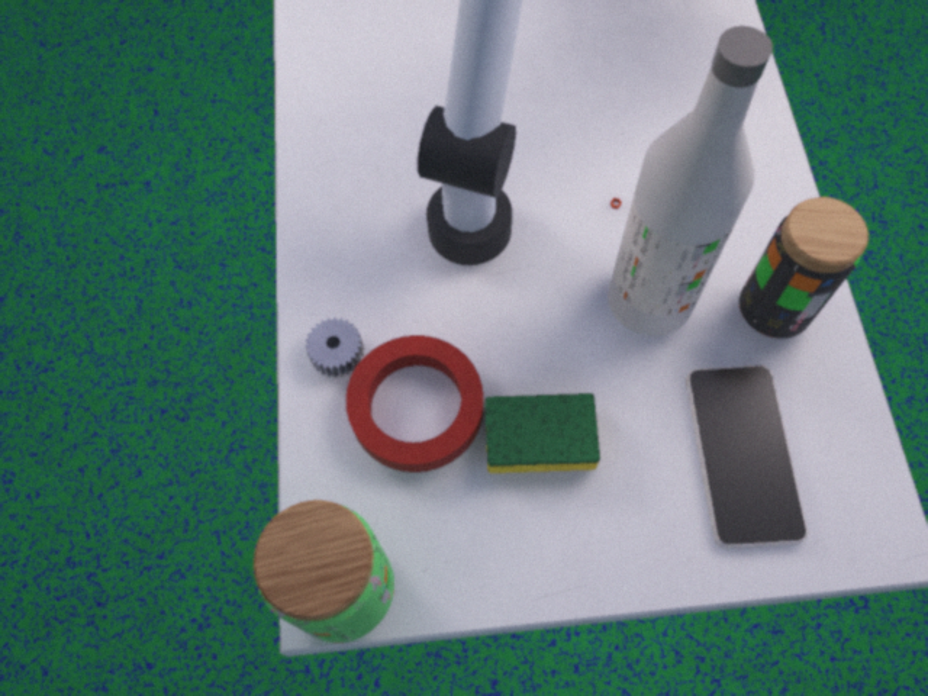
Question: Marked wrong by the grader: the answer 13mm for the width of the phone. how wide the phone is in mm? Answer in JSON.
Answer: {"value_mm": 73}

